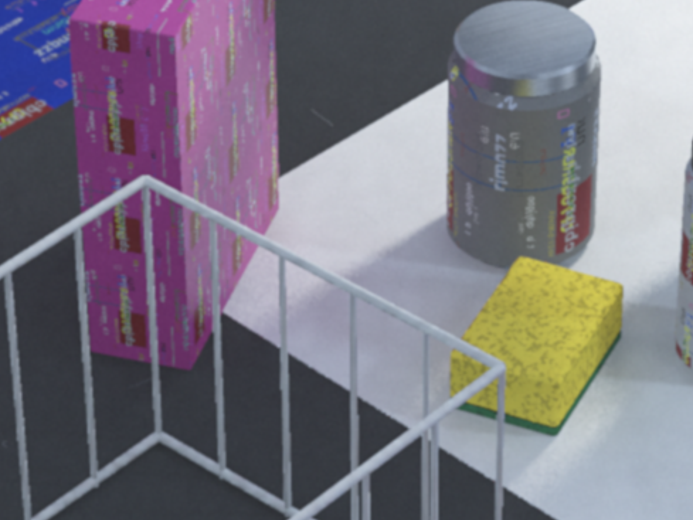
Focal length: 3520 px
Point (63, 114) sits 2.13 metres from the camera.
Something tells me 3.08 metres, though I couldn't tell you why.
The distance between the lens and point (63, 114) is 2.13 metres.
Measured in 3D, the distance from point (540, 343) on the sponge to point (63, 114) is 0.39 metres.
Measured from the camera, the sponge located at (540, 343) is 1.89 metres away.
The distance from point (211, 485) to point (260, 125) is 0.23 metres.
